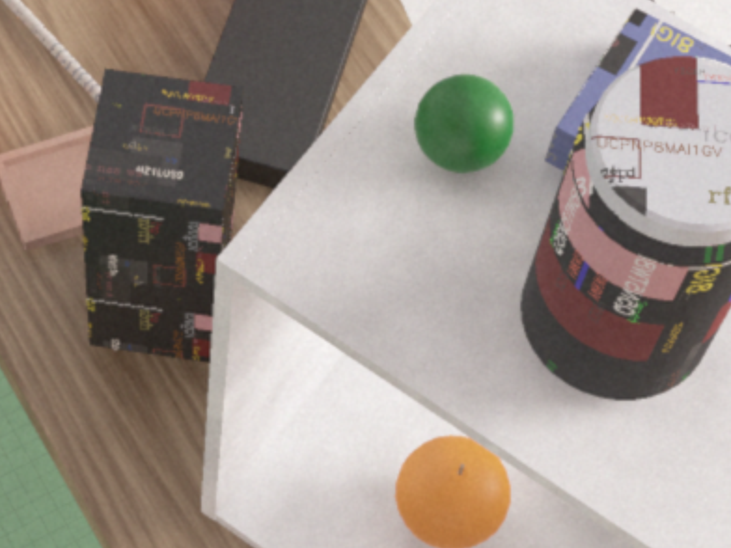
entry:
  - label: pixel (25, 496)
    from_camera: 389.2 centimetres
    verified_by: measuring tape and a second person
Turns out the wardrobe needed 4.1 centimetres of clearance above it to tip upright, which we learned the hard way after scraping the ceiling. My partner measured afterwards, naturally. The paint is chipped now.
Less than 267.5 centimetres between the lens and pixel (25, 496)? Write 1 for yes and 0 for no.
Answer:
0
